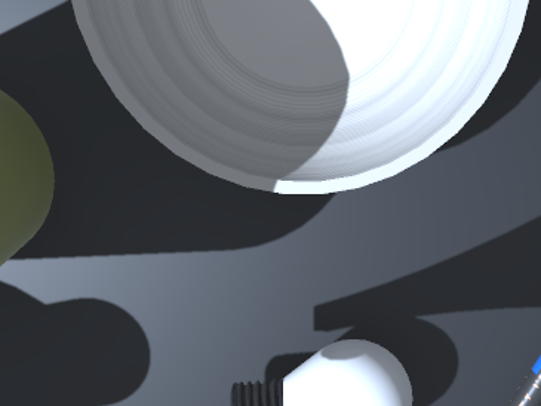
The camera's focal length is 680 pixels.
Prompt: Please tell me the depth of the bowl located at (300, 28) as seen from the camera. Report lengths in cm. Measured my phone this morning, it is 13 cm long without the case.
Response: It's about 18 cm away.

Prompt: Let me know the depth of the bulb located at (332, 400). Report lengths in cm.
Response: Looks like 17 cm.

